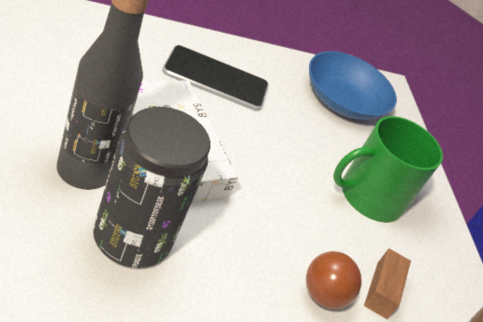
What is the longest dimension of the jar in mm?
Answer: approximately 157 millimeters
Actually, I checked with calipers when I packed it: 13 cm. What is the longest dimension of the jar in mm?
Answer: 130 millimeters
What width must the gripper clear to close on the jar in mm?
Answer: approximately 63 millimeters
